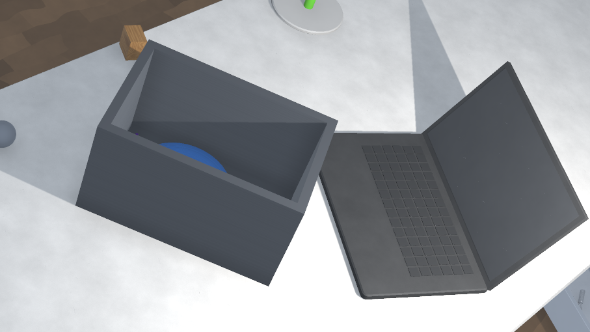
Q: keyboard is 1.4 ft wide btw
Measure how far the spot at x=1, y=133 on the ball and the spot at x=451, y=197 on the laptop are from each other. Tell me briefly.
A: About 2.4 ft apart.
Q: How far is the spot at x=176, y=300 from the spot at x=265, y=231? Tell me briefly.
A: About 0.5 ft.
